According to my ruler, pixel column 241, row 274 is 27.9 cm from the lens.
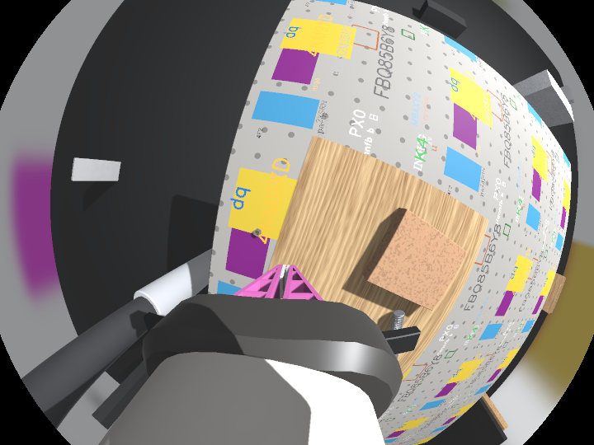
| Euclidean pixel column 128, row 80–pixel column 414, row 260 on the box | 246.3 cm |
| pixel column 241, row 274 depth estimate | 27.9 cm |
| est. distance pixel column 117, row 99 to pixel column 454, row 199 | 249 cm |
